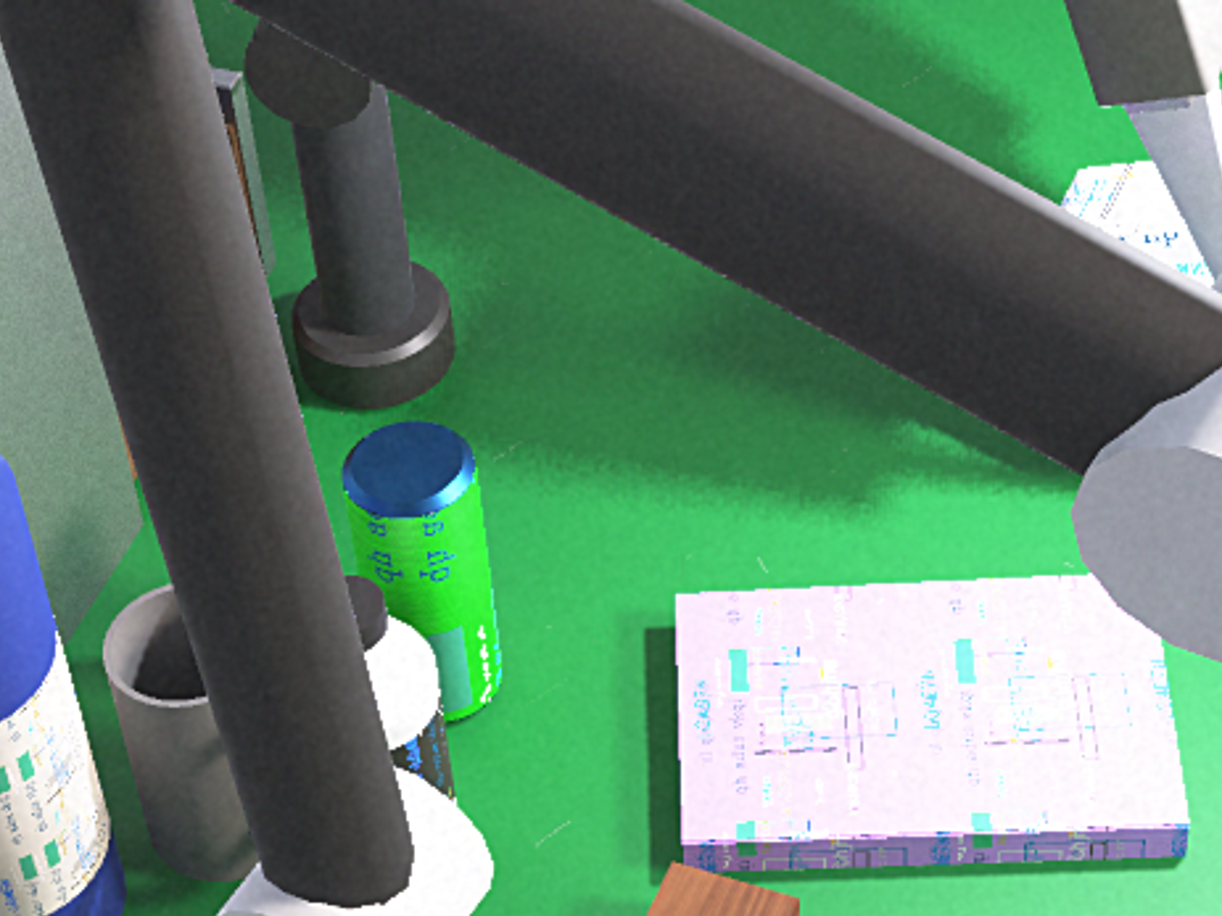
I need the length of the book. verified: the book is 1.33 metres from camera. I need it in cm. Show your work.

Depth ≈ 133.0 cm (from the question)
Edges: (679, 731), (1169, 714)
Span in pixels = √((1169 − 679)² + (731 − 714)²) = 490 px
Focal length ≈ 3330 px
Physical span = depth × span in pixels ÷ focal length = 133.0 × 490 ÷ 3330 = 19.6 cm
